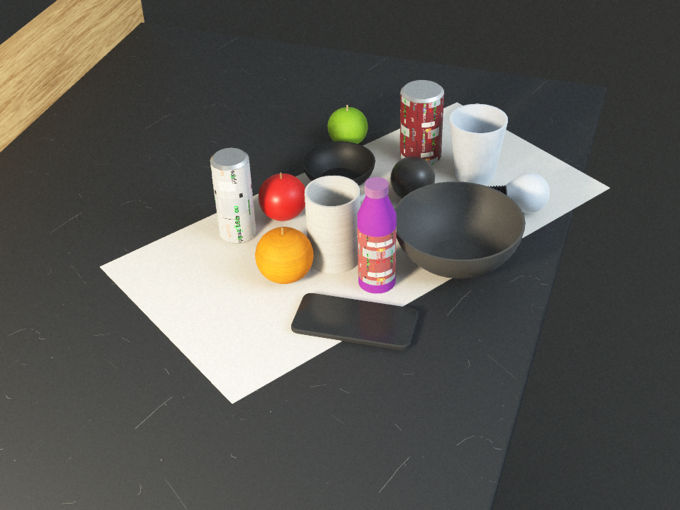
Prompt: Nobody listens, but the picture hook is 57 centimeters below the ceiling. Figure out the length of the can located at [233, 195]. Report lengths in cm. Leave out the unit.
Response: 14

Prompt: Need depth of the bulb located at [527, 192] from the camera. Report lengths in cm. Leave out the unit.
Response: 144

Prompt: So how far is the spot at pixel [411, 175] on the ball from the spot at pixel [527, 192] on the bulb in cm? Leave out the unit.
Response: 17

